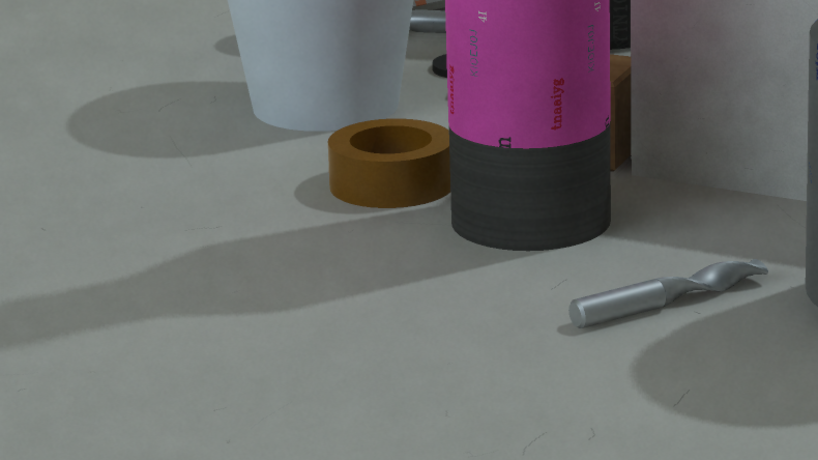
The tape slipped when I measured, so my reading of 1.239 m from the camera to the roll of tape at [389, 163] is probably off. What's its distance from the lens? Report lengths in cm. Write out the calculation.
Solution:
Real size ~ 4.6 cm
Opposite edges: (328, 165), (448, 161)
Size in the image = sqrt((448 - 328)**2 + (165 - 161)**2) = 120 px
Focal length ~ 2860 px
Depth = focal length * real size / size in the image = 2860 * 4.6 / 120 = 109.6 cm
